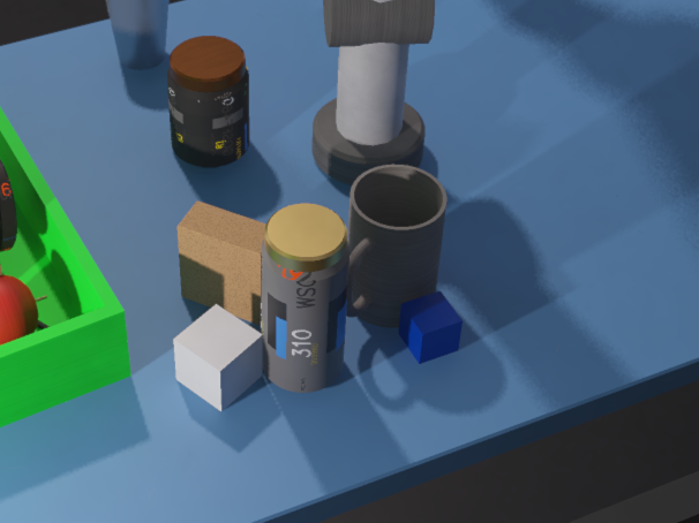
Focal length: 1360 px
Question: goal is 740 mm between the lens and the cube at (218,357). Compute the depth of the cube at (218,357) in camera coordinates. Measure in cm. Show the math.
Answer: Physical size ≈ 7.0 cm
Opposite edges: (183, 331), (254, 382)
Size in pixels = √((254 − 183)² + (382 − 331)²) = 87 px
Distance from the camera = focal length × physical size ÷ size in pixels = 1360 × 7.0 ÷ 87 = 109.4 cm
